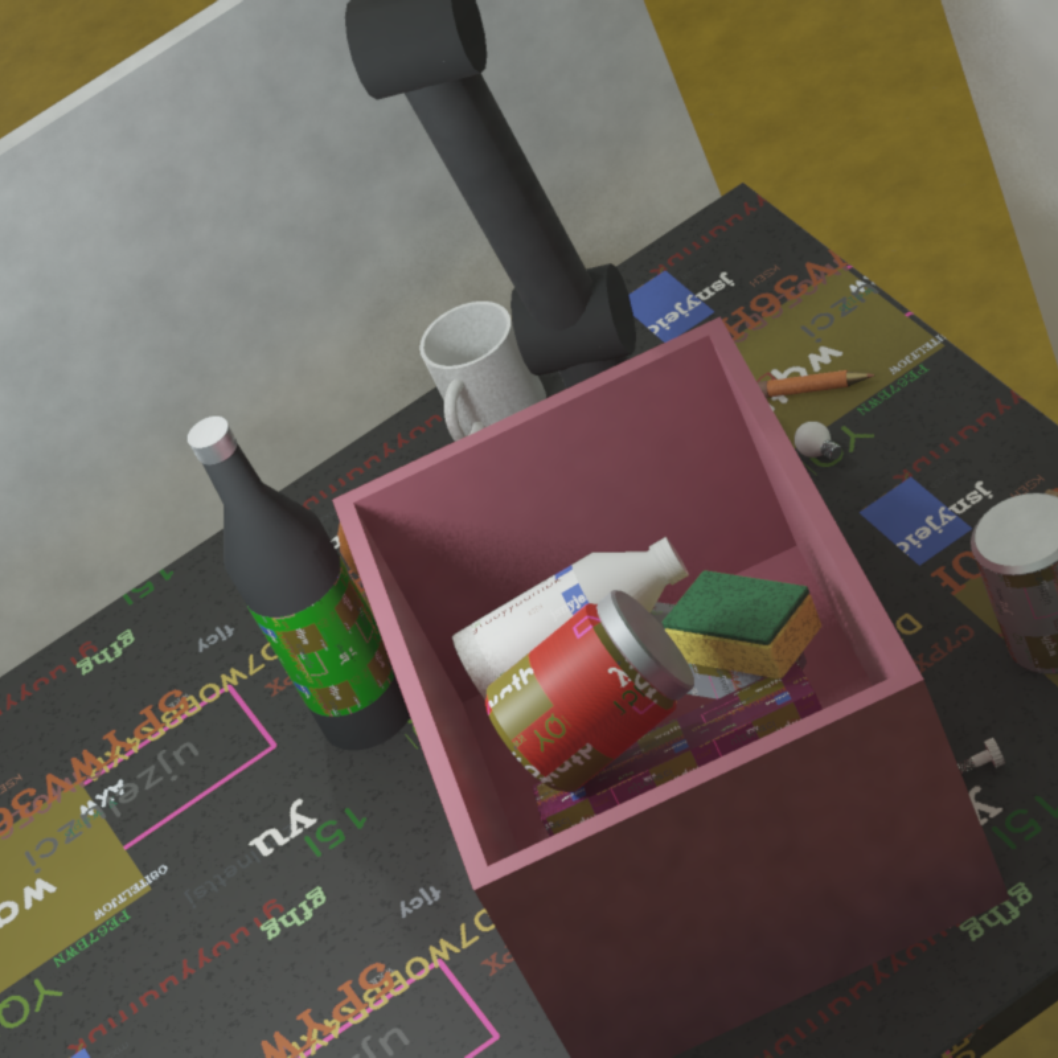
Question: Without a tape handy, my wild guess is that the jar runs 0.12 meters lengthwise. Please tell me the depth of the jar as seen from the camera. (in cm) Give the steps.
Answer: Physical size ≈ 12.6 cm
Edges: (513, 753), (664, 629)
Size in pixels = √((664 − 513)² + (753 − 629)²) = 195 px
Focal length ≈ 3150 px
Distance from the camera = focal length × physical size ÷ size in pixels = 3150 × 12.6 ÷ 195 = 203.5 cm
